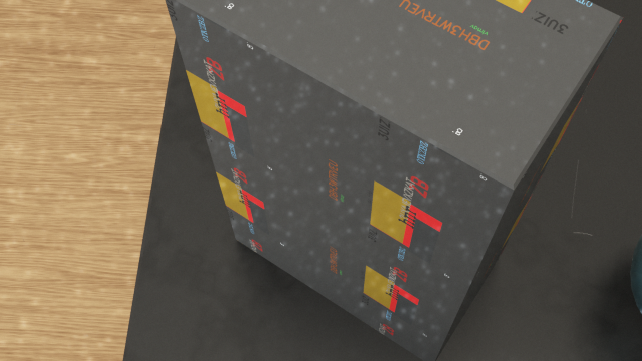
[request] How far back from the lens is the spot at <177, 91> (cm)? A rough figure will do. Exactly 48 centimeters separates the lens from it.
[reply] 48 centimeters
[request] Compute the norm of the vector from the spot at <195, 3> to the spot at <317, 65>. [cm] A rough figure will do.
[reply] 4 centimeters
